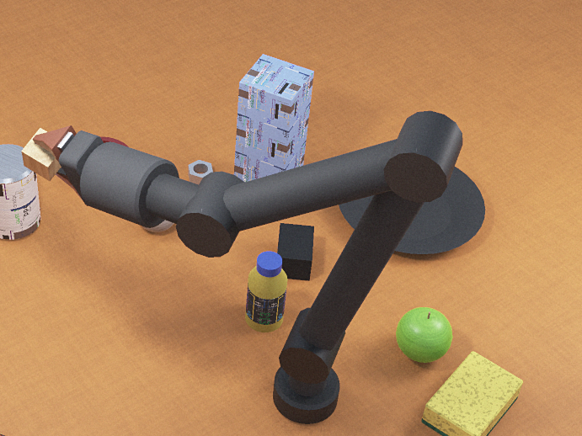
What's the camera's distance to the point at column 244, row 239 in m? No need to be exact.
1.6 m
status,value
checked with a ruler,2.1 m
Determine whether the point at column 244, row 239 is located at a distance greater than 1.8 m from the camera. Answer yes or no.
yes
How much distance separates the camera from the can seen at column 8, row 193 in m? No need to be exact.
2 m
